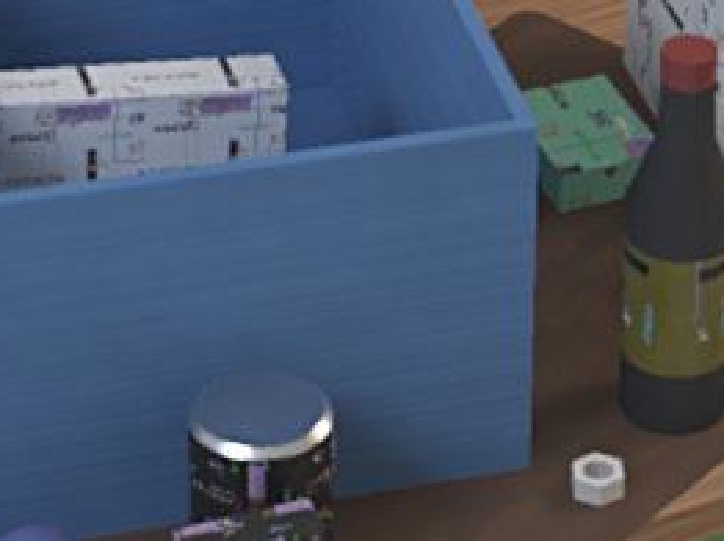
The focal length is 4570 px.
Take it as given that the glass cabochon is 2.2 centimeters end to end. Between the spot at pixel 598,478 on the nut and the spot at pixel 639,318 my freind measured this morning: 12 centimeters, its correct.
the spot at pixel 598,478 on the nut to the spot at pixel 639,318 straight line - 12 centimeters
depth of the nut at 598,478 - 331 centimeters
